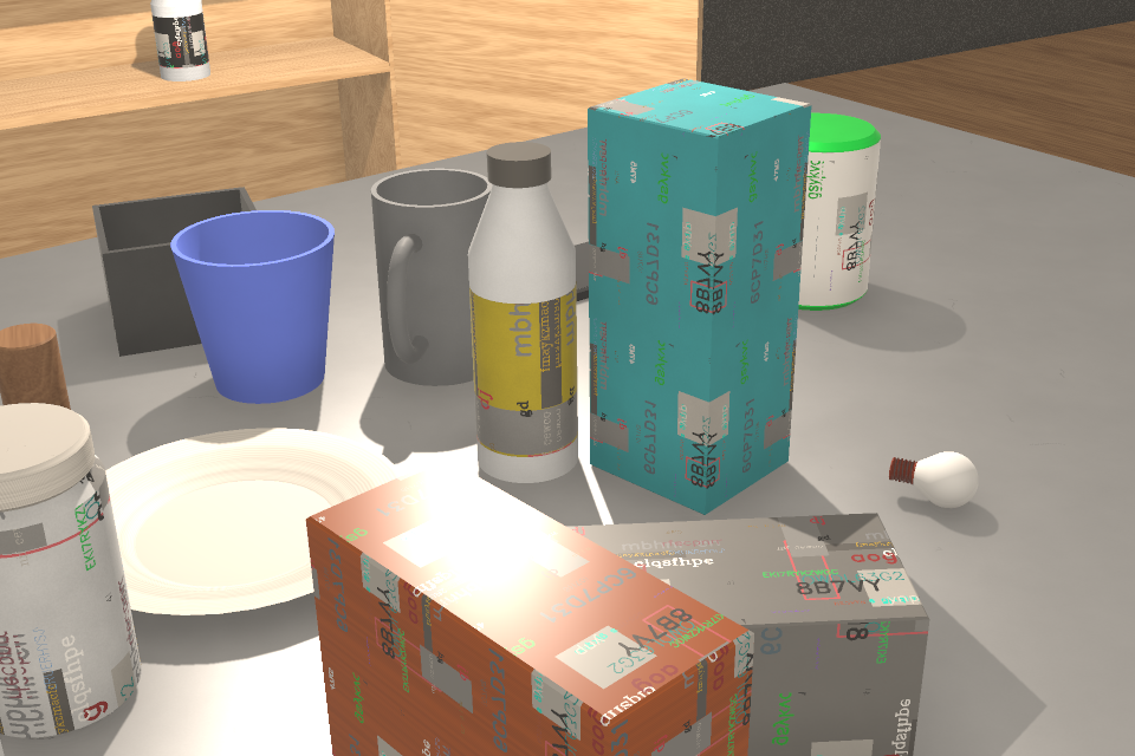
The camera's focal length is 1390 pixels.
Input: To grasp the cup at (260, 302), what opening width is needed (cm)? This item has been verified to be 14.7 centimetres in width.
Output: 14.7
